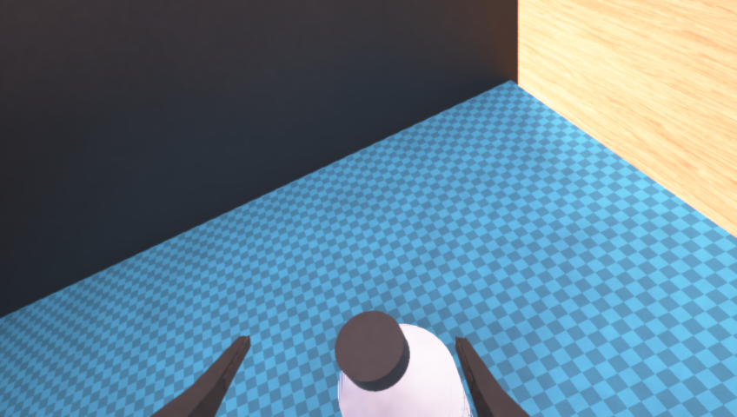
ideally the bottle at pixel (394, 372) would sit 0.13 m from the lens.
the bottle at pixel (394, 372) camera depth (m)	0.154
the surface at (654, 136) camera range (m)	1.221
